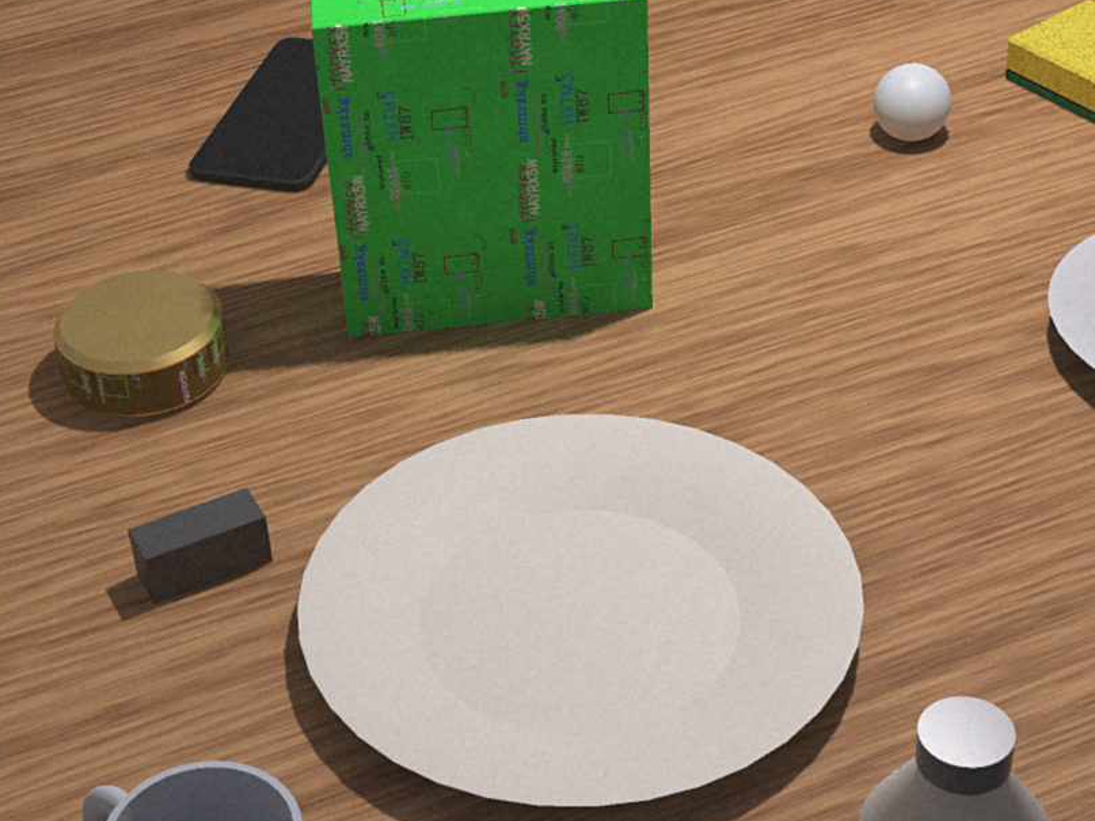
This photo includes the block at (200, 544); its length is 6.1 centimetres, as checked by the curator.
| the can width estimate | 8.2 centimetres. |
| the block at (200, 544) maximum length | 6.1 centimetres. |
